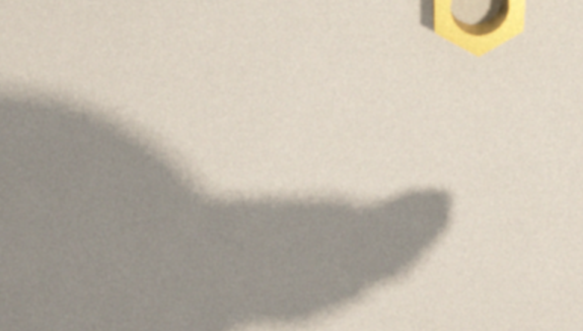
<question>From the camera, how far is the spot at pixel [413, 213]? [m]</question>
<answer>0.193</answer>
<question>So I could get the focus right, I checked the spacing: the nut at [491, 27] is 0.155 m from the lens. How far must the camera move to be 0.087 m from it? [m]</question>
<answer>0.068</answer>
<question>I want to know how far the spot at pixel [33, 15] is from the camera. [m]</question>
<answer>0.173</answer>
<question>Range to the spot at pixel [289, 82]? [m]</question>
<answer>0.172</answer>
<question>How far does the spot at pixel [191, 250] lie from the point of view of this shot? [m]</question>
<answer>0.194</answer>
